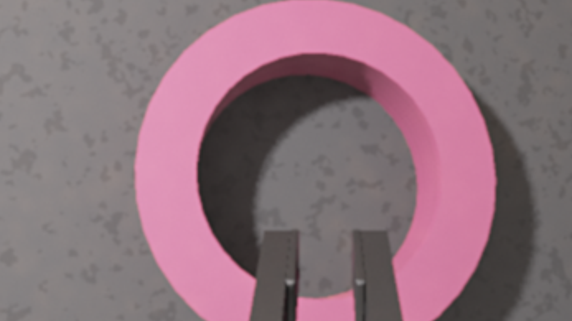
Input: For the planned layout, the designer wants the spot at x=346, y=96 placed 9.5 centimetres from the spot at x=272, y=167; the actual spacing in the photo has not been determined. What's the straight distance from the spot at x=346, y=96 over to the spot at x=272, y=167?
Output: 3.6 centimetres
